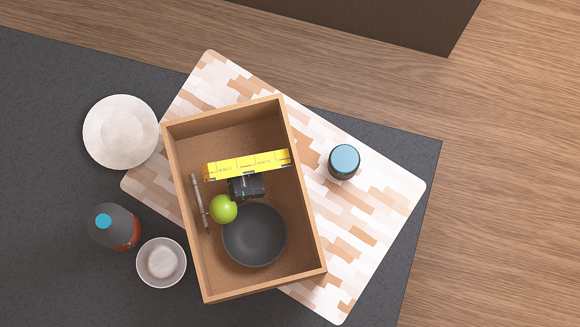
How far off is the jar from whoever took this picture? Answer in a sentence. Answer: The jar has a depth from the camera of 9 feet.
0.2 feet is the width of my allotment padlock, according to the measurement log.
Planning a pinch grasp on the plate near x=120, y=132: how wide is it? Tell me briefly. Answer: The plate near x=120, y=132 has a width of 0.6 feet.
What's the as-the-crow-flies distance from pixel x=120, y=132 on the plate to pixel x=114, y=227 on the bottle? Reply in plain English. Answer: Straight-line distance, pixel x=120, y=132 on the plate to pixel x=114, y=227 on the bottle: 1.2 feet.
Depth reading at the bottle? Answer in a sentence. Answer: The range from the camera to the bottle is 8.5 feet.
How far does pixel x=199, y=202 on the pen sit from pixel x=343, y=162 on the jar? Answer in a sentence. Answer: Measured in 3D, the distance from pixel x=343, y=162 on the jar to pixel x=199, y=202 on the pen is 1.1 feet.
